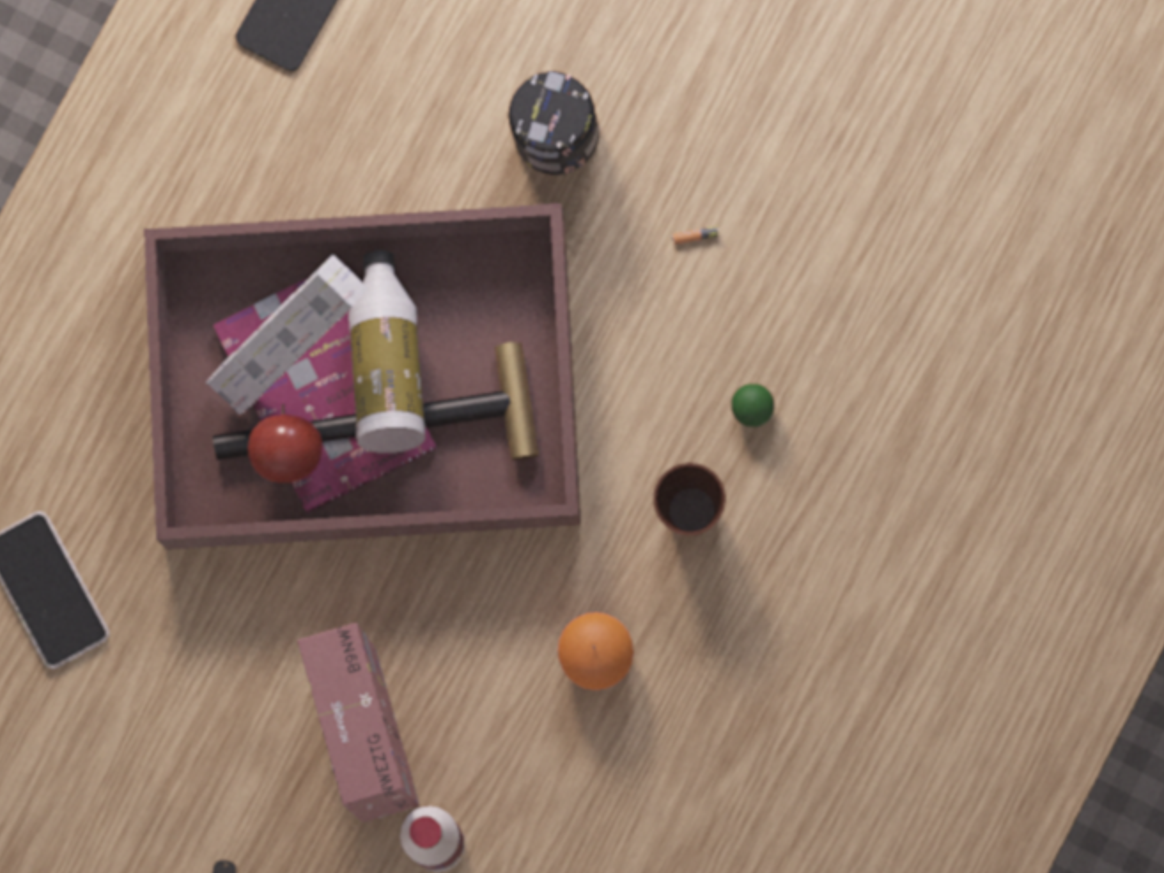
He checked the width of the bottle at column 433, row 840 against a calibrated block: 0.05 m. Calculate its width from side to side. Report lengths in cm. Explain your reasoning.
Actual size = 5.0 cm (as stated)
There's nothing to calculate: the width is 5.0 cm.
